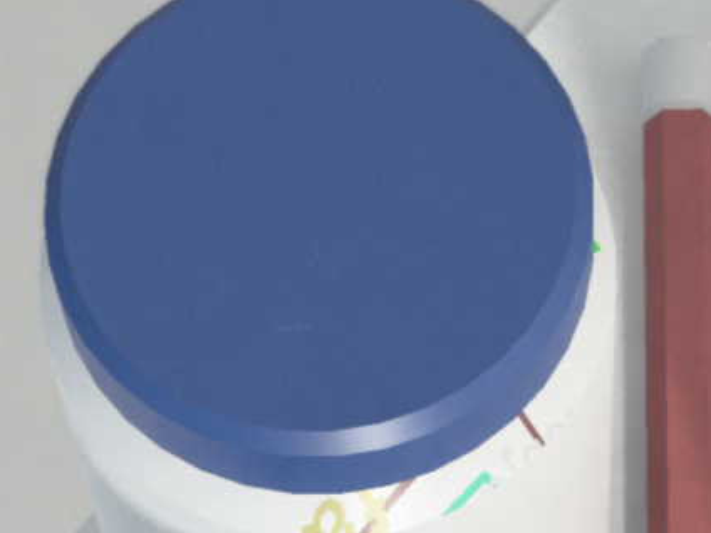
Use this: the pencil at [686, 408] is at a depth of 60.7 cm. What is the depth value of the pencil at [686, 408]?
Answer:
60.7 cm
